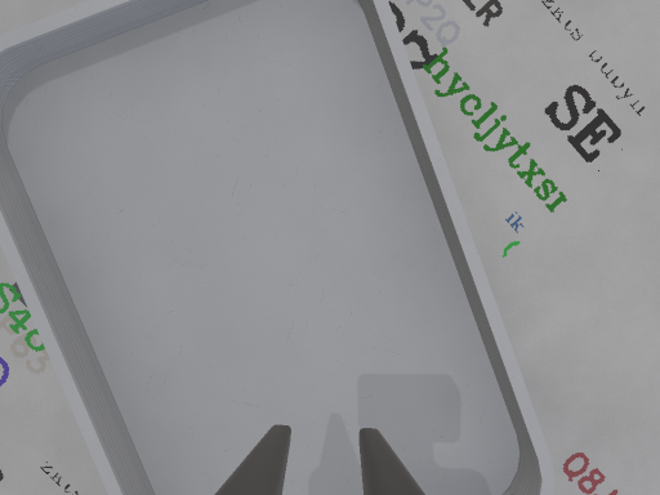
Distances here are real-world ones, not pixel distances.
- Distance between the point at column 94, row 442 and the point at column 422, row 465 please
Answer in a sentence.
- Between the point at column 94, row 442 and the point at column 422, row 465, the distance is 5.9 in.
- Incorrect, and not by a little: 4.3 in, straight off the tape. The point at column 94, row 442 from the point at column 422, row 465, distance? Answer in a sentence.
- Taking depth into account, the point at column 94, row 442 and the point at column 422, row 465 are 4.3 in apart.
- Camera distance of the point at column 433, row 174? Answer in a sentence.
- The z-distance from the camera to the point at column 433, row 174 is 6.4 in.
